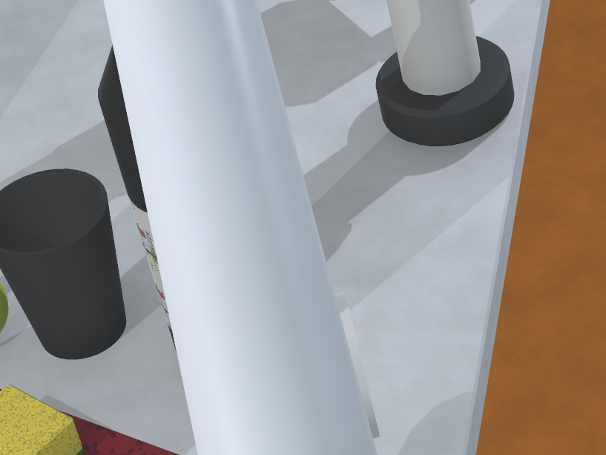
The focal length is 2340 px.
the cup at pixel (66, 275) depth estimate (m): 1.6
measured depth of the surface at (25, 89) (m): 1.92
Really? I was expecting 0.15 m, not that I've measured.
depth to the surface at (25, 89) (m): 1.92
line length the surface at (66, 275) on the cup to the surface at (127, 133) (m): 0.16
